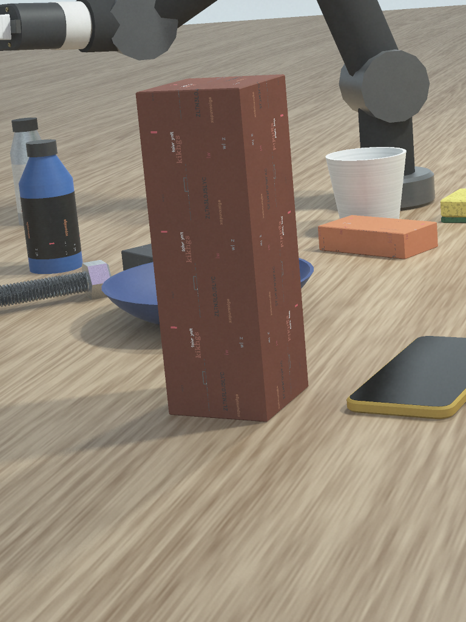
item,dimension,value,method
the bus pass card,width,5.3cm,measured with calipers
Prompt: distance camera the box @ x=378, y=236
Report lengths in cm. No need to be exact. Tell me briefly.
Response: Along the camera's viewing axis, the box @ x=378, y=236 is 128cm out.

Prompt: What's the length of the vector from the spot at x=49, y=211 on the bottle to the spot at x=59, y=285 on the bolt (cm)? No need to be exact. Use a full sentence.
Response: Between the spot at x=49, y=211 on the bottle and the spot at x=59, y=285 on the bolt, the distance is 14cm.

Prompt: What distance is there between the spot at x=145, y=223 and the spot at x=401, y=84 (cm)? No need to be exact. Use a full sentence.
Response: The direct distance between the spot at x=145, y=223 and the spot at x=401, y=84 works out to 33cm.

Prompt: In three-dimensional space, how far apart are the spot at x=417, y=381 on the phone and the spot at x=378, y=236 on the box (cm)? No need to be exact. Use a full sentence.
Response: Between the spot at x=417, y=381 on the phone and the spot at x=378, y=236 on the box, the distance is 41cm.

